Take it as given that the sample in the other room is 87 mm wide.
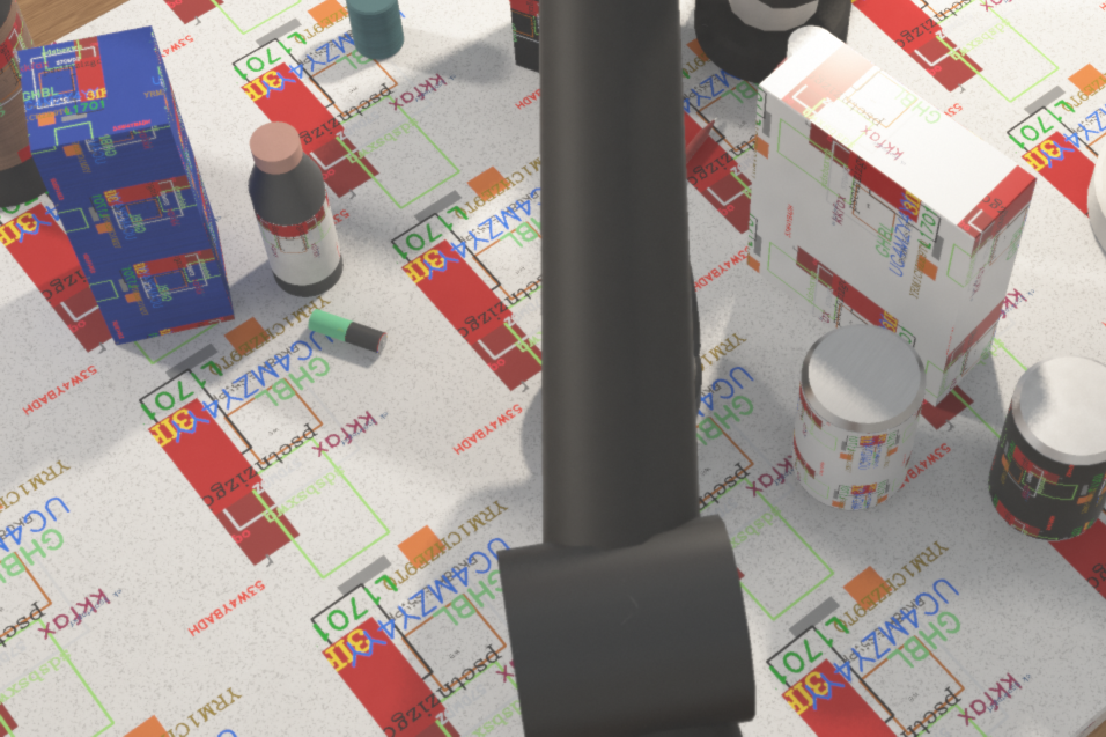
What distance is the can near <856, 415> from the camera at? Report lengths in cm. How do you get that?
Physical size ≈ 7.1 cm
Opposite edges: (797, 405), (915, 429)
Size in the image = sqrt((915 - 797)^2 + (429 - 405)^2) = 120 px
Focal length ≈ 2040 px
Distance from the camera = focal length * physical size / size in the image = 2040 * 7.1 / 120 = 120.7 cm
